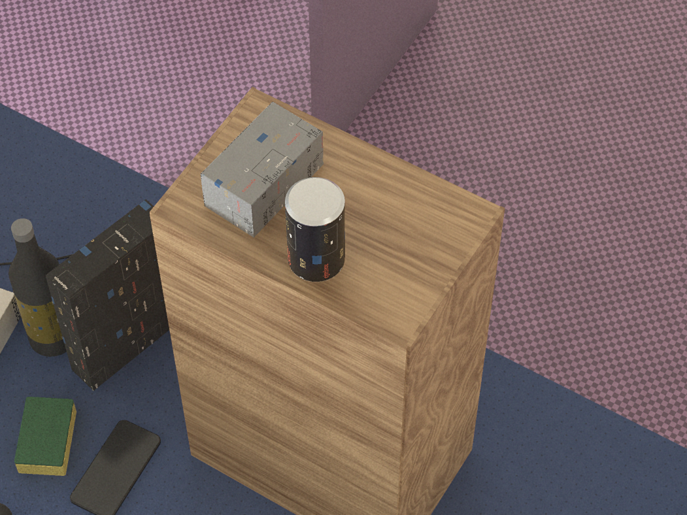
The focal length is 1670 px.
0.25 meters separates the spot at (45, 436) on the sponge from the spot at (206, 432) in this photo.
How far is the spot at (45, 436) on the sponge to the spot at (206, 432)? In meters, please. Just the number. 0.25
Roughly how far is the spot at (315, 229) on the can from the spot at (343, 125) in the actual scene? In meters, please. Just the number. 1.99
